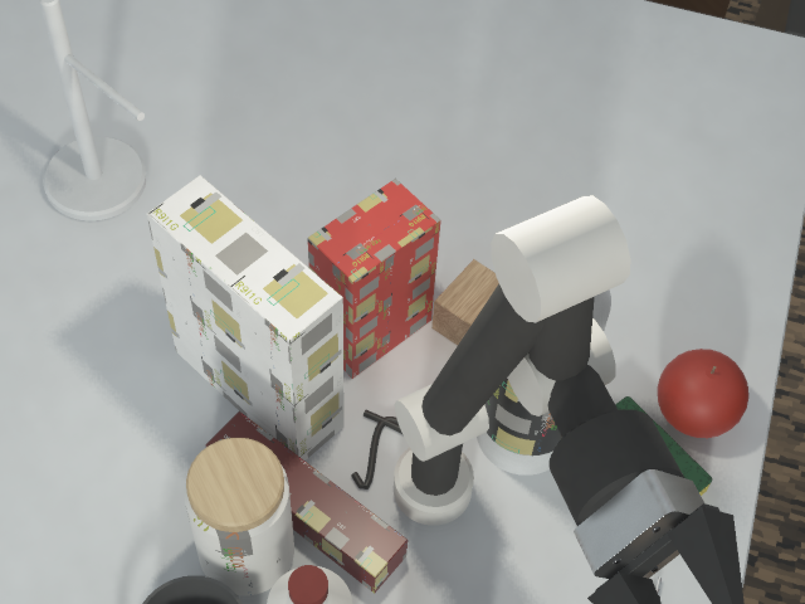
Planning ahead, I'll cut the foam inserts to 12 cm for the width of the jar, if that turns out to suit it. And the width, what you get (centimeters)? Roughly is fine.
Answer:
8
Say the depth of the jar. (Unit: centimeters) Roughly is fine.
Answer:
103
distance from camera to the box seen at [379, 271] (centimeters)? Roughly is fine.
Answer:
115
